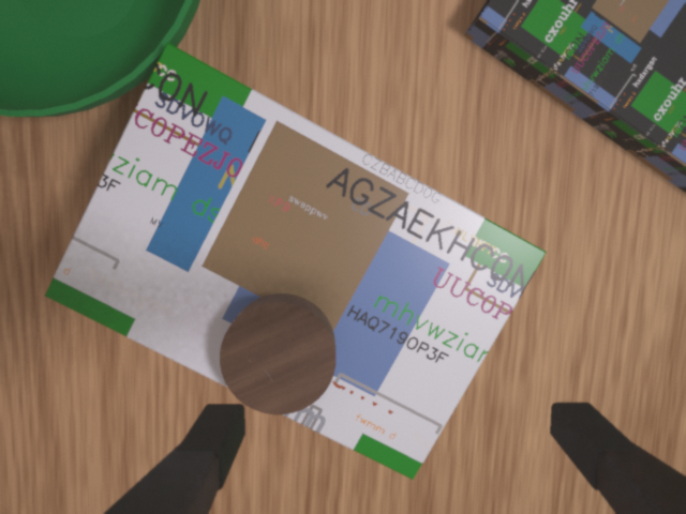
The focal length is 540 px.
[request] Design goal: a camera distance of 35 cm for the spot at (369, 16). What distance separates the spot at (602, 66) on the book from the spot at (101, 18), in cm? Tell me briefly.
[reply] I get 28.8 cm.
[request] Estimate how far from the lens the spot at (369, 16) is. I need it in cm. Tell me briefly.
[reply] Looks like 32.2 cm.
